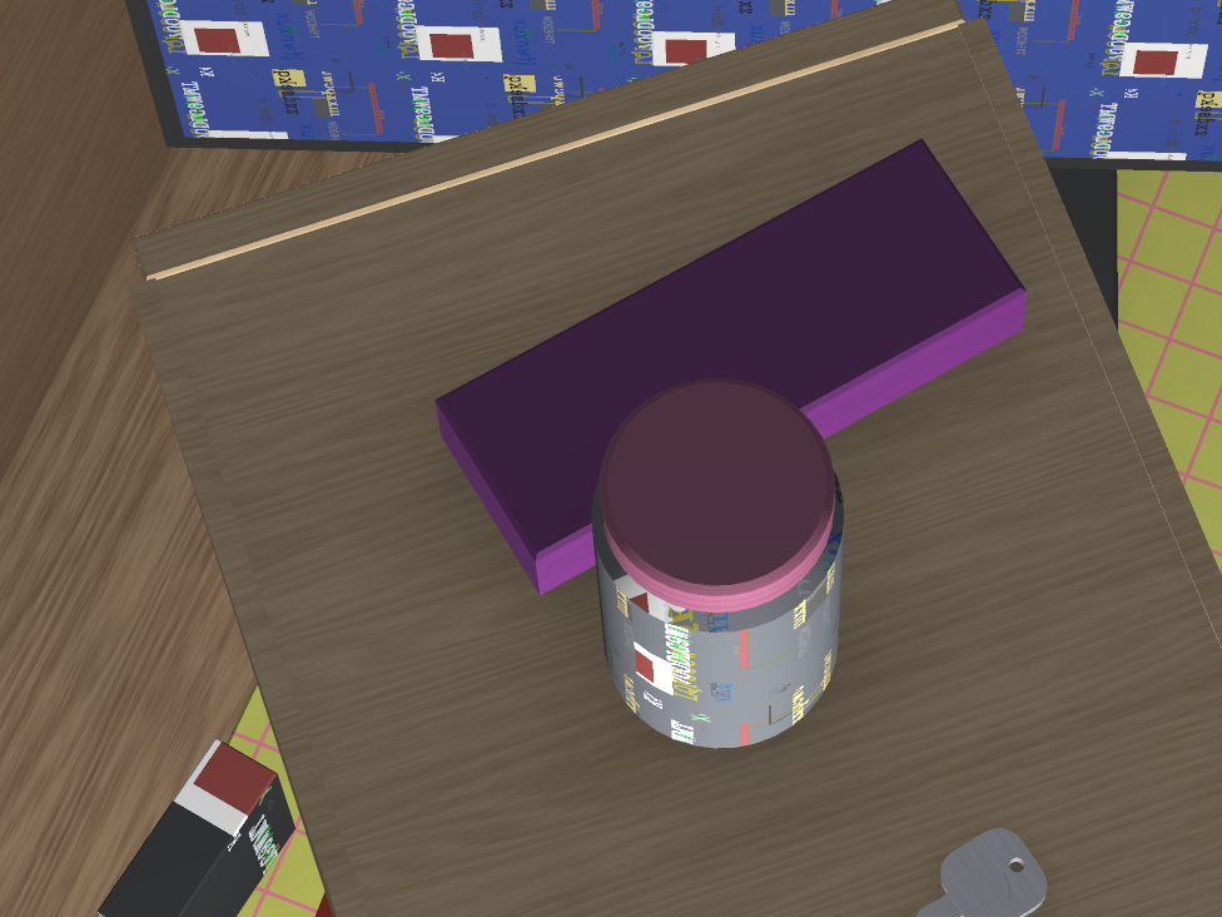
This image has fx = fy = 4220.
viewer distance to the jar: 102 centimeters.
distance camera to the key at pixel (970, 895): 110 centimeters.
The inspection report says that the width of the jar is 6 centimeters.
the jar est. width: 6 centimeters.
